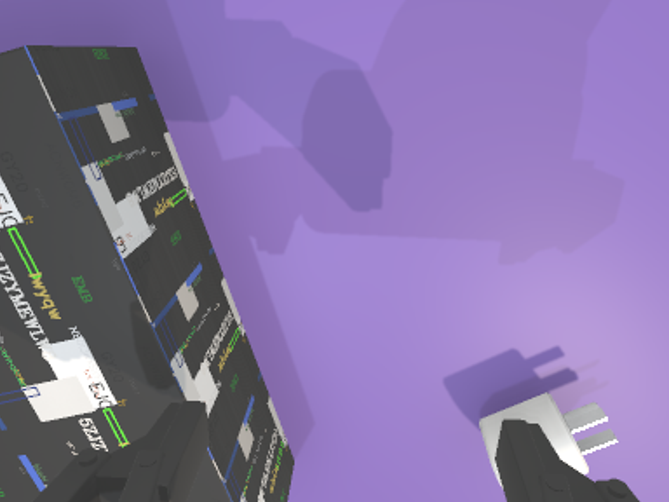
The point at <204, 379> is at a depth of 17.8 cm.
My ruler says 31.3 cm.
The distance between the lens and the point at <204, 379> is 31.3 cm.
